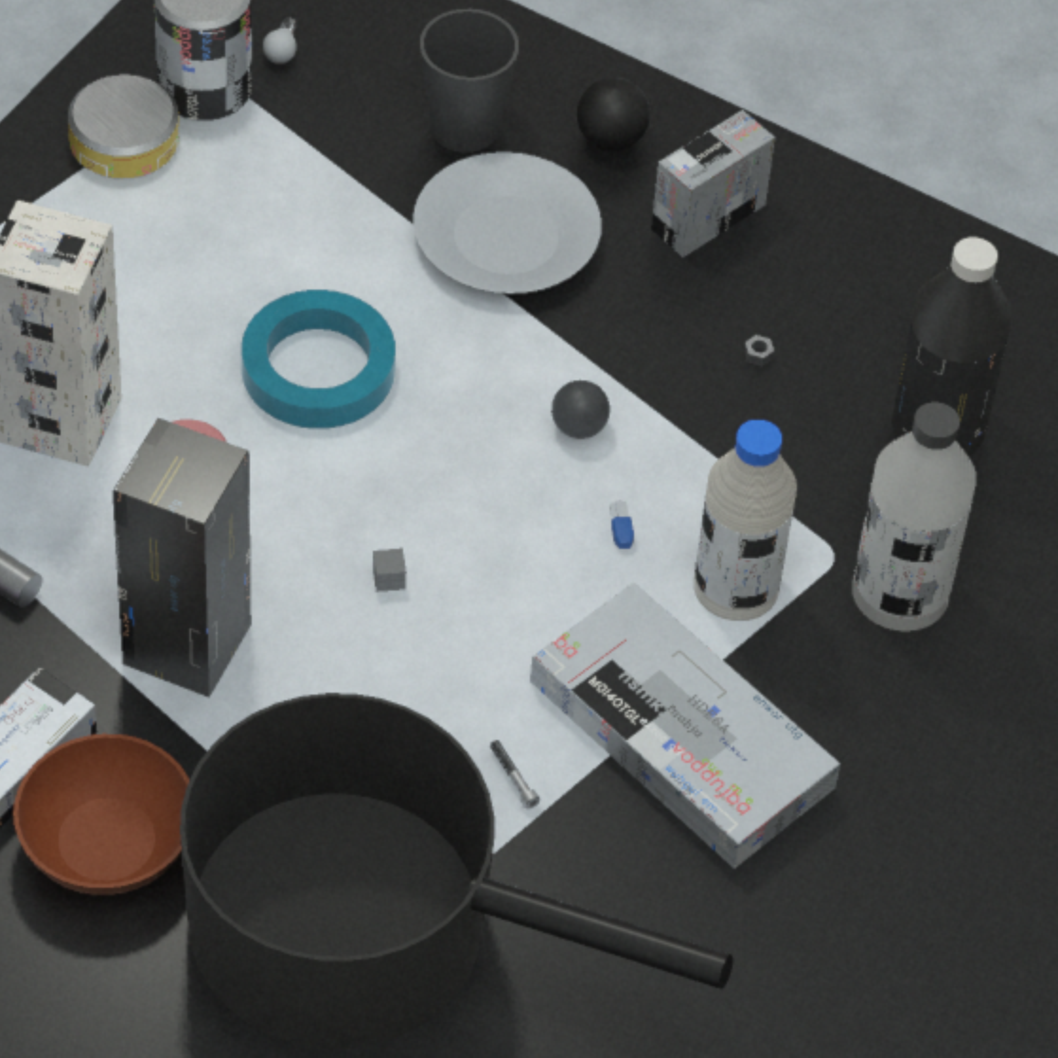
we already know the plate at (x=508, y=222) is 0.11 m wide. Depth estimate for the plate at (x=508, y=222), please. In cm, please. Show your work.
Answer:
Actual size = 11.0 cm, as given
Opposite edges: (413, 223), (600, 223)
Apparent size = 600 − 413 = 187 px
Focal length ≈ 3750 px
Distance from the camera = focal length × actual size / apparent size = 3750 × 11.0 / 187 = 220.6 cm
